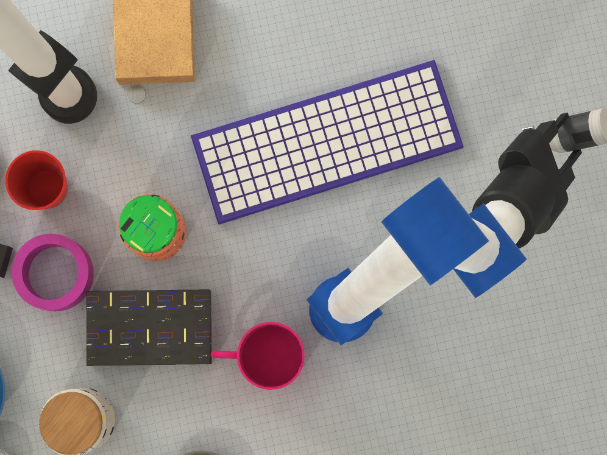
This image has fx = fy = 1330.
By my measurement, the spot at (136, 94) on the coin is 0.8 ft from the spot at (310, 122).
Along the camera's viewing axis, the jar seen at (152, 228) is 5.6 ft out.
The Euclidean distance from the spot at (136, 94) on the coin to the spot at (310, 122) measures 0.8 ft.
